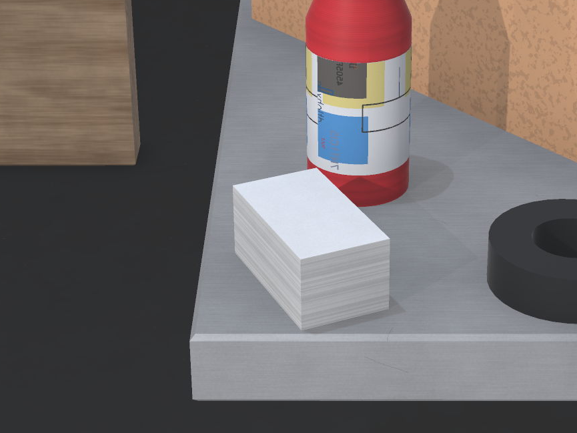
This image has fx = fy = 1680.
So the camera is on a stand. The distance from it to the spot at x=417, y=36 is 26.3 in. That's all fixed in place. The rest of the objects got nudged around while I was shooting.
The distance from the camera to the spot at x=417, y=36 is 26.3 in.
